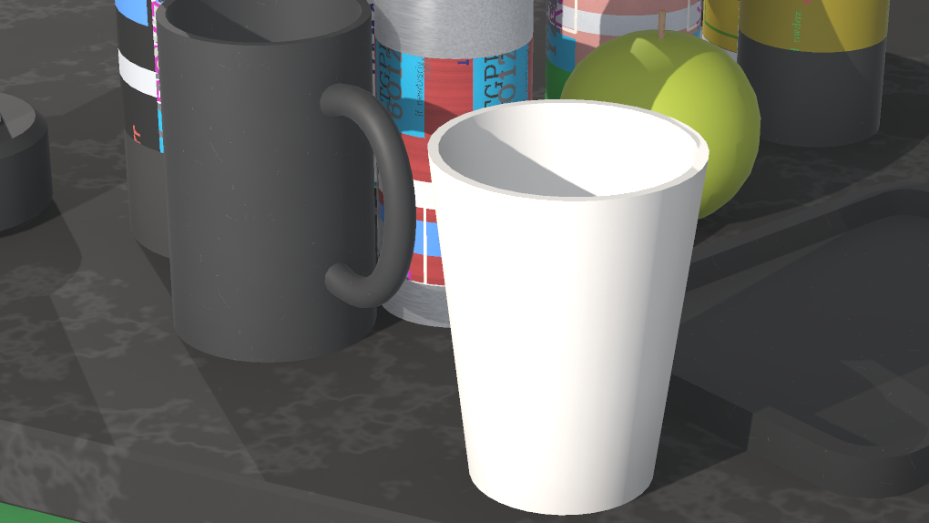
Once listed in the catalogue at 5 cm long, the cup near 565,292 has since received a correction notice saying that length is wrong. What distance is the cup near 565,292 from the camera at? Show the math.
Real size ≈ 12.0 cm
Opposite edges: (561, 99), (614, 507)
Size in pixels = √((614 - 561)² + (507 - 99)²) = 411 px
Focal length ≈ 2340 px
Distance from the camera = focal length × real size / size in pixels = 2340 × 12.0 / 411 = 68.3 cm
